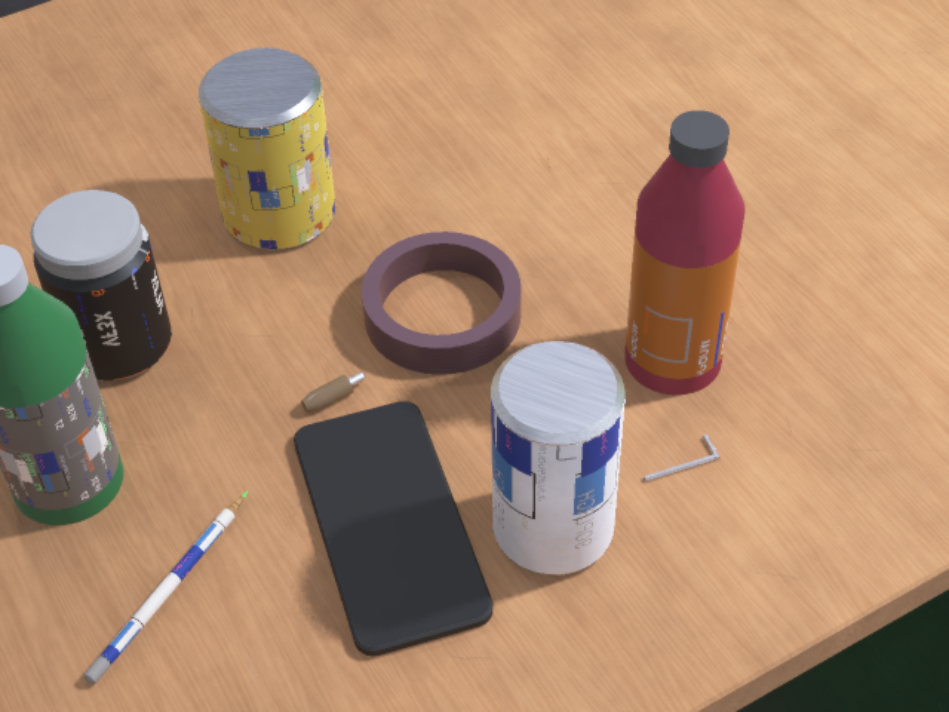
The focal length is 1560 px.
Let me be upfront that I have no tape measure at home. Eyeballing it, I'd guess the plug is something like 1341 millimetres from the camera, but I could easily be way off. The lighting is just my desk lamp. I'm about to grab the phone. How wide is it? 74 millimetres.
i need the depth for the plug 910 millimetres.
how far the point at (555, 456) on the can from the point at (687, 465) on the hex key 151 millimetres.
